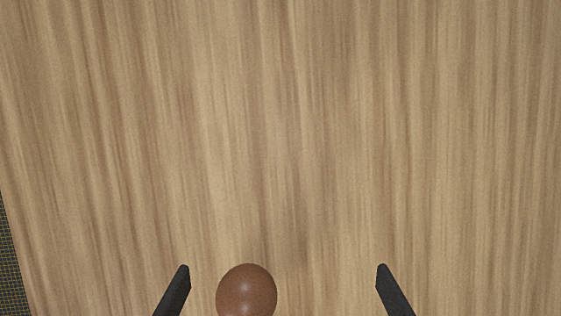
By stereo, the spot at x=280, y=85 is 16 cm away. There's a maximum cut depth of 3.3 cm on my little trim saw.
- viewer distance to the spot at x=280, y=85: 16 cm
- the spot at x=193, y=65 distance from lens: 15.7 cm
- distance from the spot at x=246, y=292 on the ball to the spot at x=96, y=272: 10.9 cm
